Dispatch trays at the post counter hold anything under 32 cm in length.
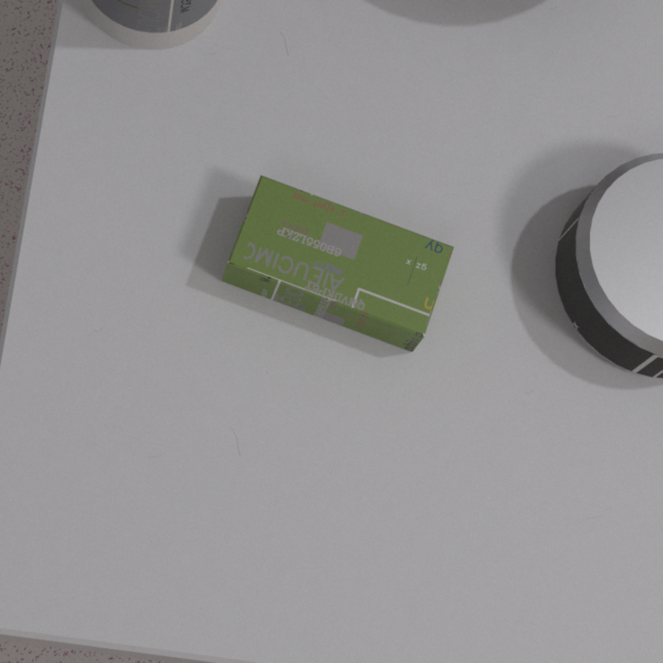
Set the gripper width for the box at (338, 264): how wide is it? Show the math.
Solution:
Depth ≈ 58.8 cm
Edge pixels: (319, 316), (358, 211)
Size in the image = √((358 − 319)² + (316 − 211)²) = 112 px
Focal length ≈ 1520 px
True size = depth × size in the image / focal length = 58.8 × 112 / 1520 = 4.3 cm
